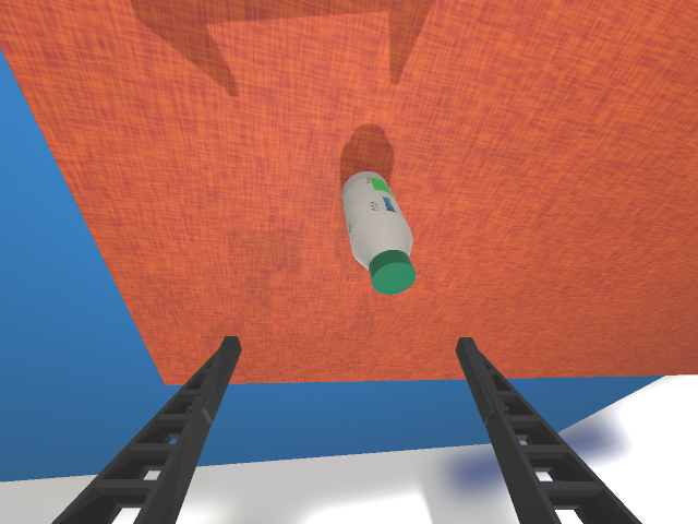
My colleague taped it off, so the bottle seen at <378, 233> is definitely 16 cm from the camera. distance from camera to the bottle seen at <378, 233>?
16 cm
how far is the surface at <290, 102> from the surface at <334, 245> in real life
12.4 cm
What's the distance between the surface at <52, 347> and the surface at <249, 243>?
195.6 cm
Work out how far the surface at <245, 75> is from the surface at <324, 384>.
217.5 cm
